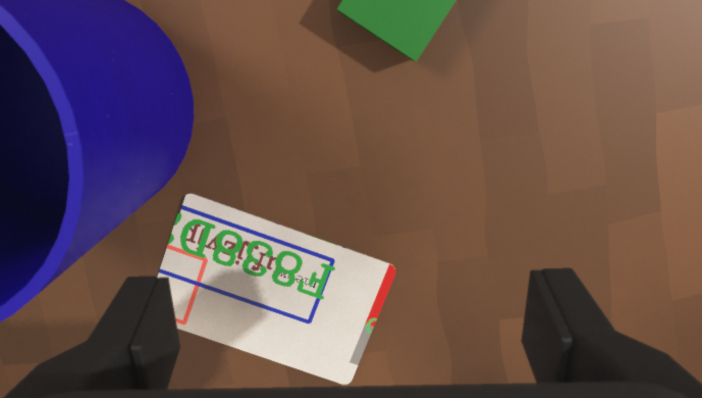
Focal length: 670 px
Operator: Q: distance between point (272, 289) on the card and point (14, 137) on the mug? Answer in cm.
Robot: Around 11 cm.
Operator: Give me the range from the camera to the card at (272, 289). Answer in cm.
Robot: Looks like 26.1 cm.
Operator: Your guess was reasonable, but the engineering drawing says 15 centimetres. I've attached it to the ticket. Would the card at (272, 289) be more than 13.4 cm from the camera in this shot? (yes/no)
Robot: Yes.
